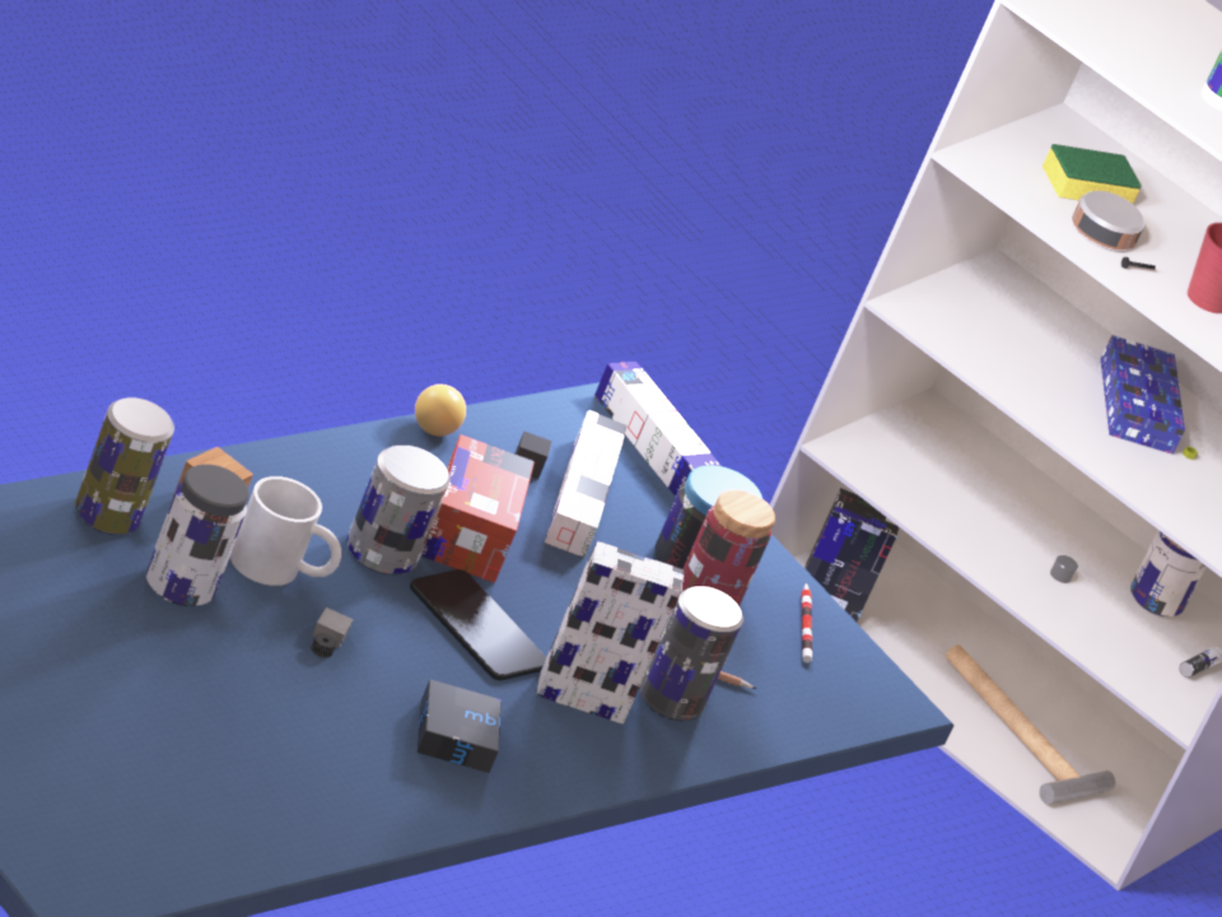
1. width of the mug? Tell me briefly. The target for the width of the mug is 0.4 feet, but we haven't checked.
Roughly 0.3 feet.
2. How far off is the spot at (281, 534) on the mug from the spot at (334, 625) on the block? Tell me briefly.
0.3 feet
